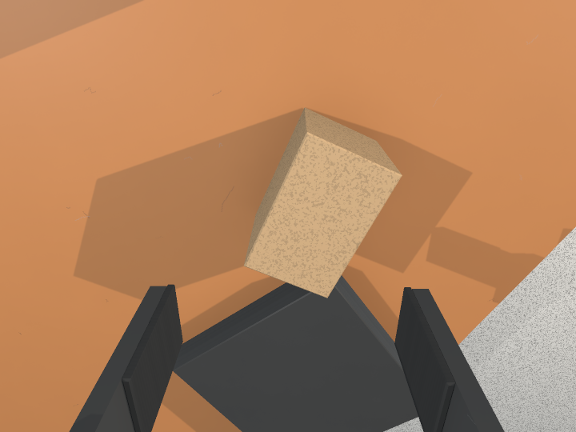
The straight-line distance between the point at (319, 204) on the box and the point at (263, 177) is 7.9 cm.
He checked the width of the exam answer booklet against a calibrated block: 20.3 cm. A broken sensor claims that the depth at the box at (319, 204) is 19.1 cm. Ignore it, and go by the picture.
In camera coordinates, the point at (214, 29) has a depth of 22.5 cm.
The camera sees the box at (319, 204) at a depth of 19.5 cm.
